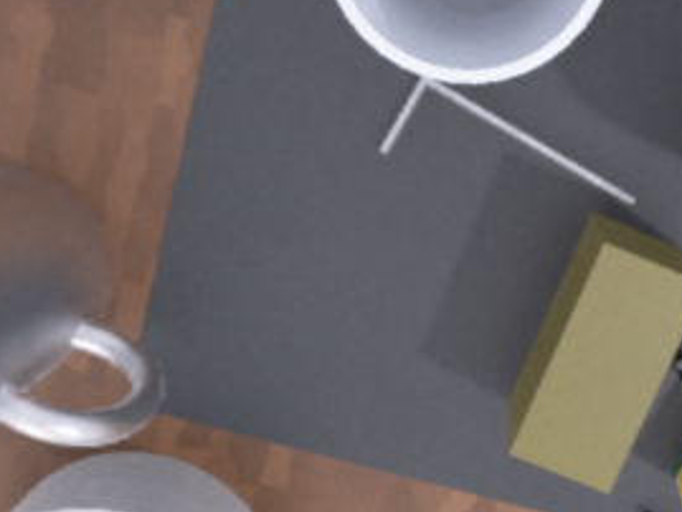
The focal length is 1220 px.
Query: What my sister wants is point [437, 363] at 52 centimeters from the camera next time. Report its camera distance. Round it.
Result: 43 centimeters.
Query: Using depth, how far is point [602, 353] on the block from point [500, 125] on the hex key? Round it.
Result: 9 centimeters.
